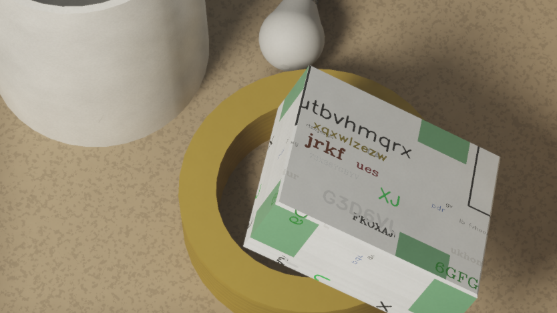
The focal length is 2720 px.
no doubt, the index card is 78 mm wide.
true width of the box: 88 mm
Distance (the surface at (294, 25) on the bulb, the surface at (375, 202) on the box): 120 mm
